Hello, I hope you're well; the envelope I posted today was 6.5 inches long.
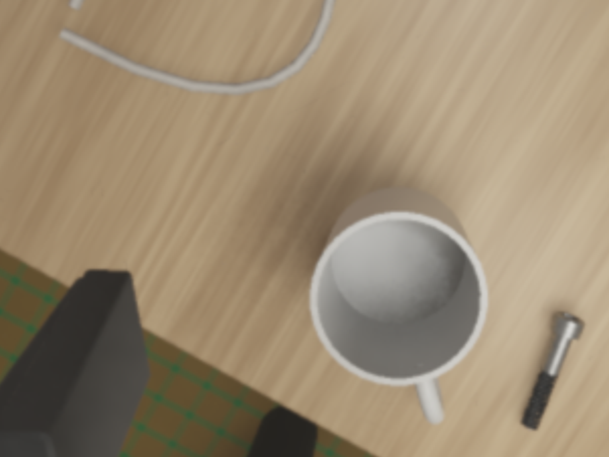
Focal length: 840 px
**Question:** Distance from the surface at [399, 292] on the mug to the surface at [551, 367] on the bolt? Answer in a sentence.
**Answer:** A string stretched from the surface at [551, 367] on the bolt to the surface at [399, 292] on the mug would measure 3.8 inches.

